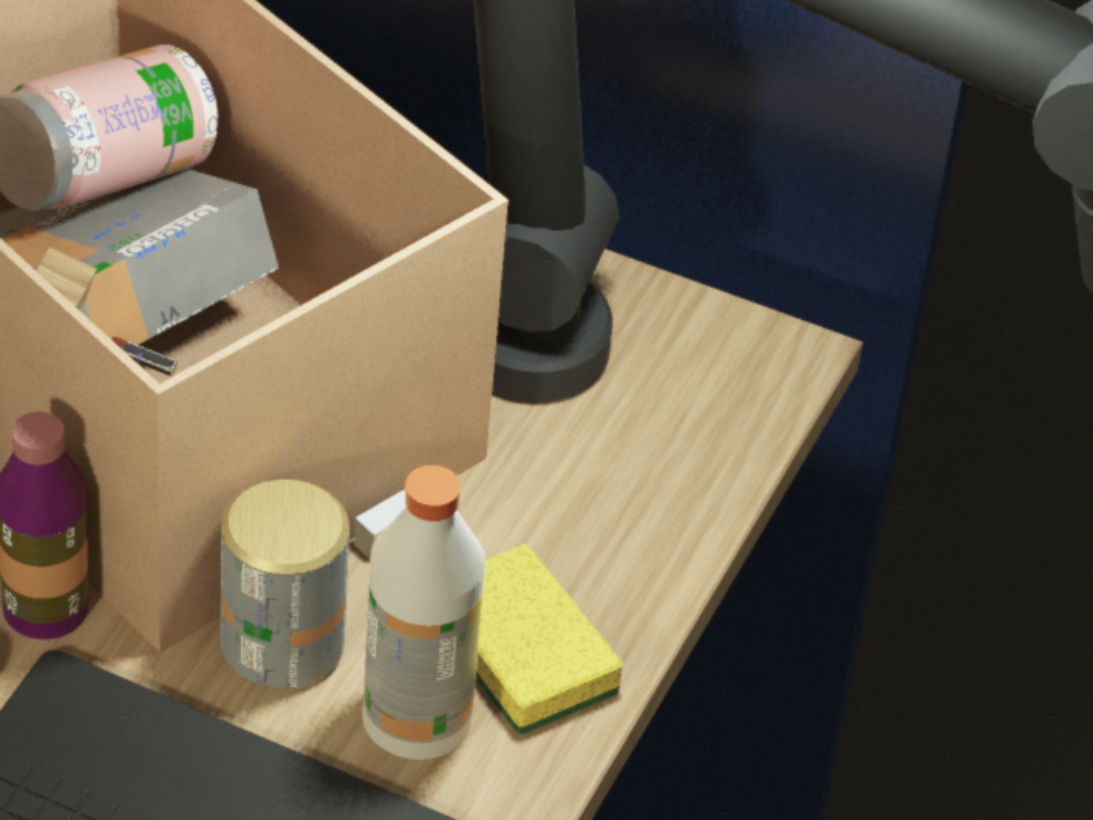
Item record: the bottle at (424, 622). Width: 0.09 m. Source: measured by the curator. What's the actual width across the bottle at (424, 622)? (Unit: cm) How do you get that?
Physical size ~ 9.0 cm (as stated)
There's nothing to calculate: the width is 9.0 cm.
